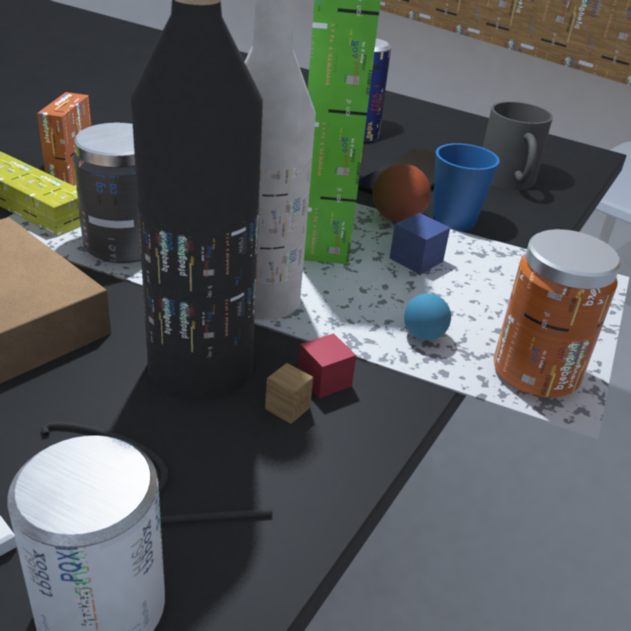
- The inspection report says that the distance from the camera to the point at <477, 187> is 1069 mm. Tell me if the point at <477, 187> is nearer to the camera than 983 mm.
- no
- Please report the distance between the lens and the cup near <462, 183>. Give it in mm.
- approx. 1064 mm
